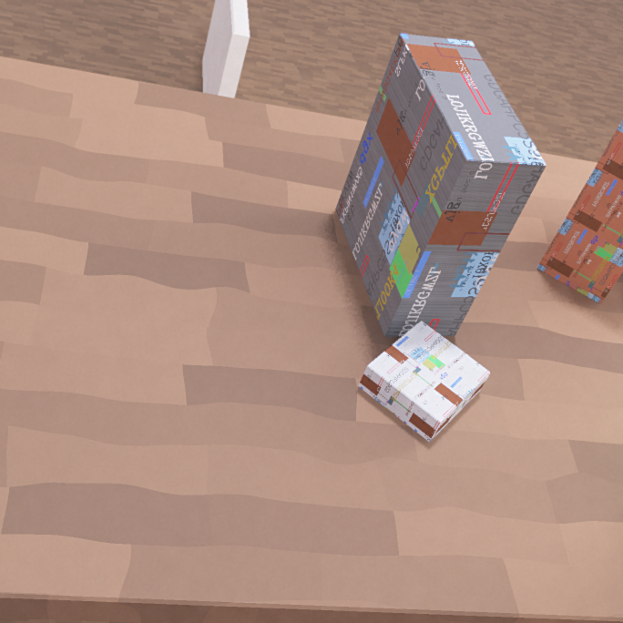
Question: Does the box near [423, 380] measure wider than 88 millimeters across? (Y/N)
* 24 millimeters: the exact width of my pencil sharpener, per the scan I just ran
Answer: N.

